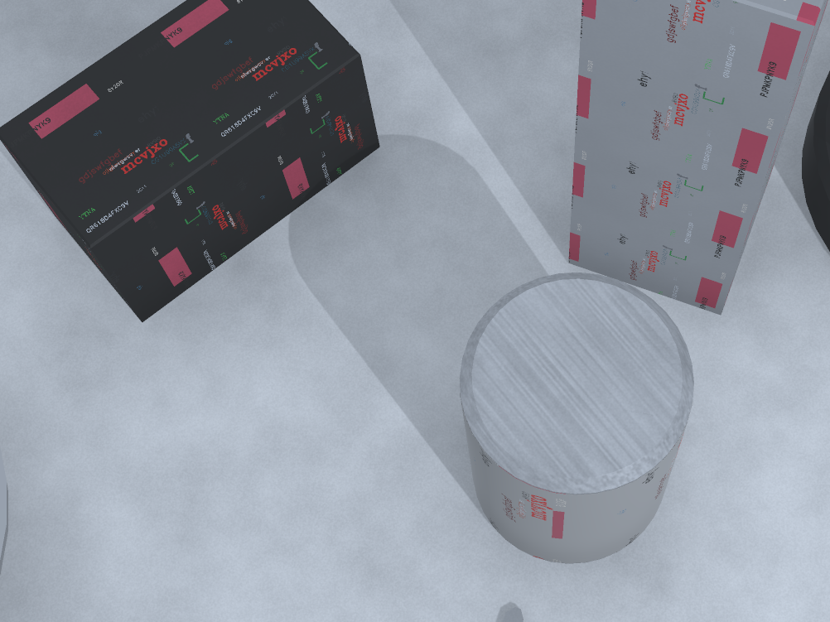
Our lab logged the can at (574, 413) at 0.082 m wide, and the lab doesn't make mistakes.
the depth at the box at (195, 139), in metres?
0.599 m
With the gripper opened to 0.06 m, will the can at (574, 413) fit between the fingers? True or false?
false
